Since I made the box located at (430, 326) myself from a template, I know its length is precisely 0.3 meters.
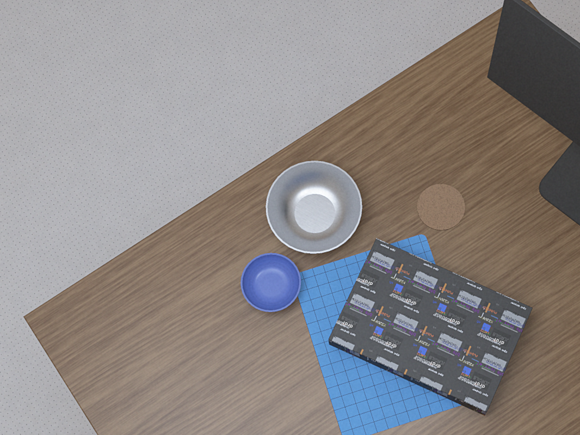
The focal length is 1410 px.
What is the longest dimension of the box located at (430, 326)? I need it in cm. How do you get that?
Actual size = 30.0 cm, as given
Answer: 30.0 cm
